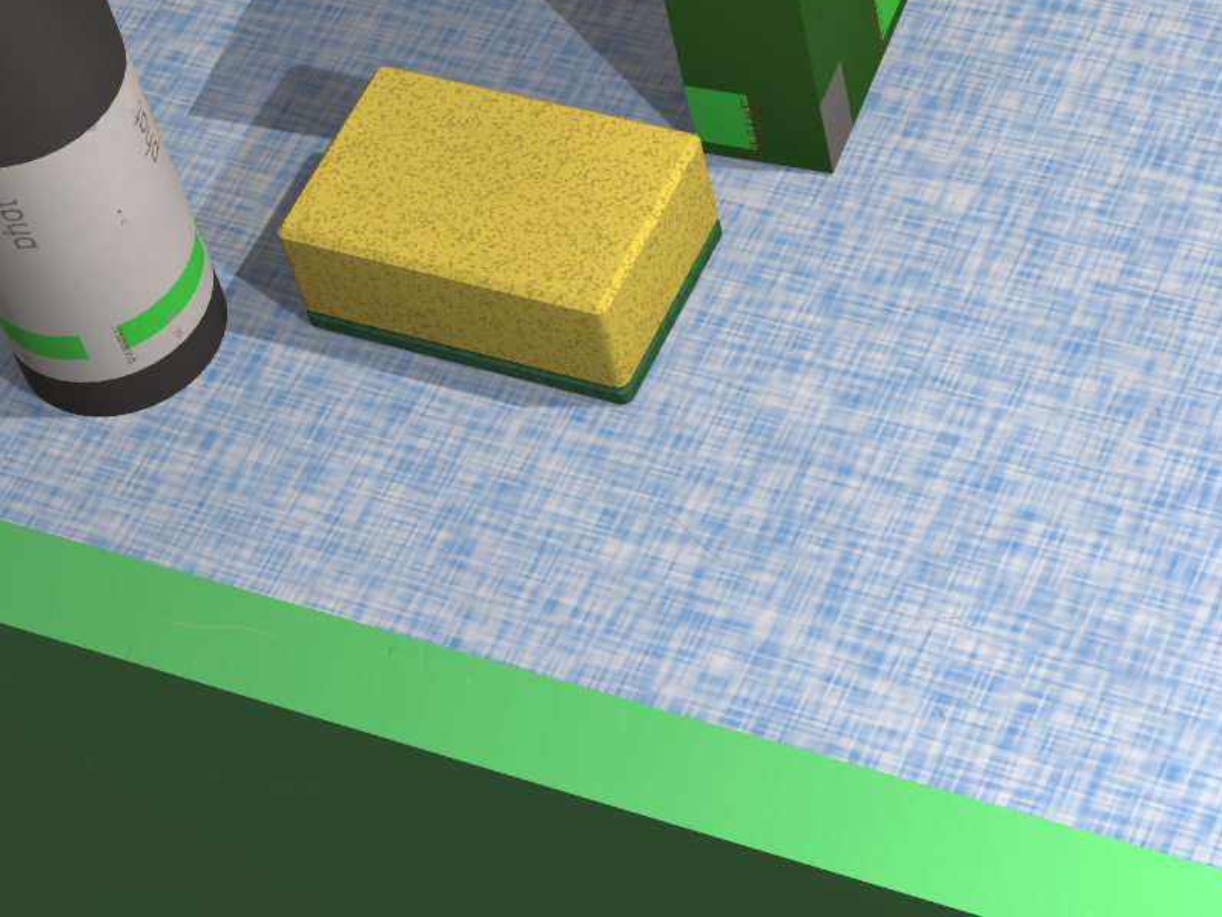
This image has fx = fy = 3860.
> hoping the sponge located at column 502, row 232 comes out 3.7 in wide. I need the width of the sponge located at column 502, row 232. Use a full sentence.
The width of the sponge located at column 502, row 232 is 2.8 in.
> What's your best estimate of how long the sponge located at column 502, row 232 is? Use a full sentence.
The span of the sponge located at column 502, row 232 along its longest direction is 4.1 in.
